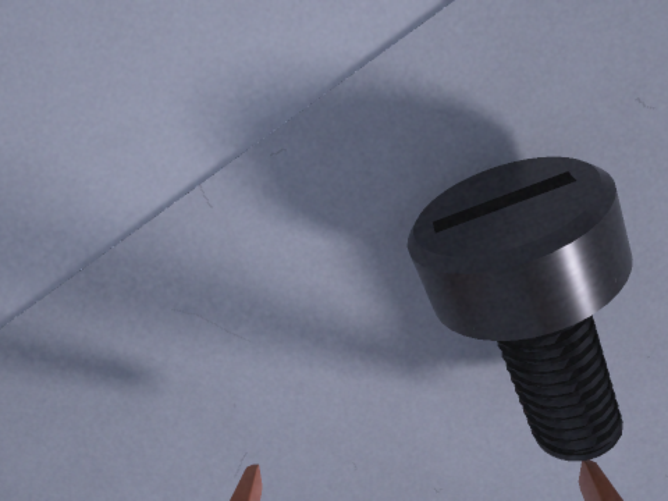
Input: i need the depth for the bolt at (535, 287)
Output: 8.9 cm
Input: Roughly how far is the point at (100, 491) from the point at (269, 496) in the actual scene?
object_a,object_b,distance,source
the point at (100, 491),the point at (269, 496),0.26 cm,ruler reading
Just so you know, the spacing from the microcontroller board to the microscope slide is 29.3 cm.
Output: That 0.26 cm doesn't fit this picture. I'd estimate 4.9 cm.
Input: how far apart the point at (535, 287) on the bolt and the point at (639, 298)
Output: 6 cm
